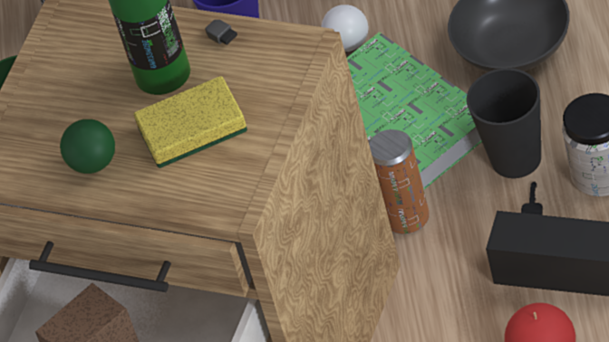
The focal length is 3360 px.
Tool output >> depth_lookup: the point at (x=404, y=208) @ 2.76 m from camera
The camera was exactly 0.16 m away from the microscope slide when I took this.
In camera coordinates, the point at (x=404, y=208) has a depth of 2.76 m.
